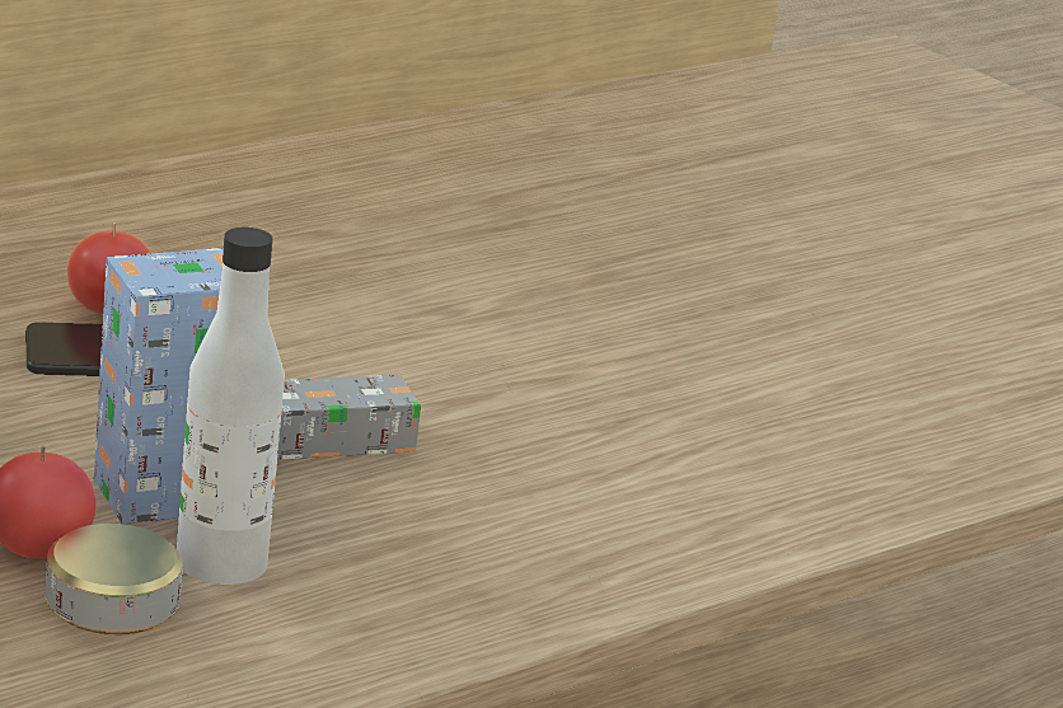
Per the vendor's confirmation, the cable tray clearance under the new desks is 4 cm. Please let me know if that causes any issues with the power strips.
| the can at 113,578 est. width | 8 cm. |
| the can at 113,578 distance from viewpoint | 169 cm. |
